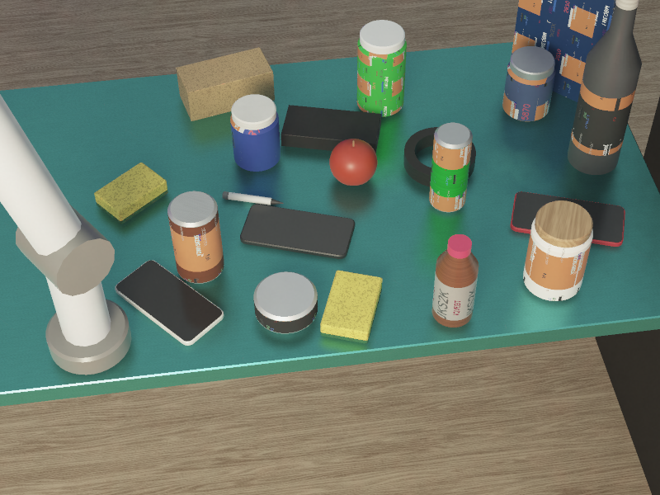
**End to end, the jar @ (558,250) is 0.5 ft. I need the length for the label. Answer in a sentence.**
It's 0.5 ft long.

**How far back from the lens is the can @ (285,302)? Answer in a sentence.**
The camera is 5.5 ft from the can @ (285,302).

